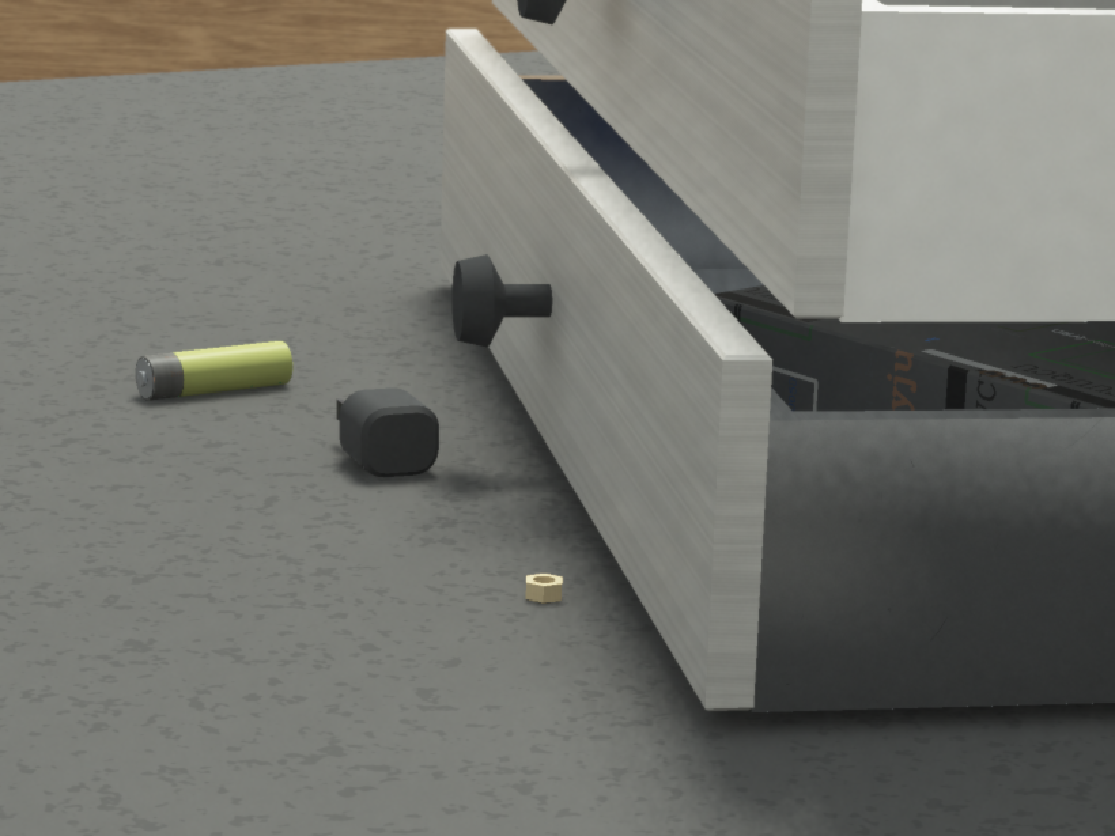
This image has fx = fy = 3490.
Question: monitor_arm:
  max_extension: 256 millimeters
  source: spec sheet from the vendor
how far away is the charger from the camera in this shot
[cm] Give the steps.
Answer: True size ≈ 3.0 cm
Opposite edges: (339, 435), (438, 429)
Apparent size = √((438 - 339)² + (435 - 429)²) = 99 px
Depth = focal length × true size / apparent size = 3490 × 3.0 / 99 = 105.8 cm
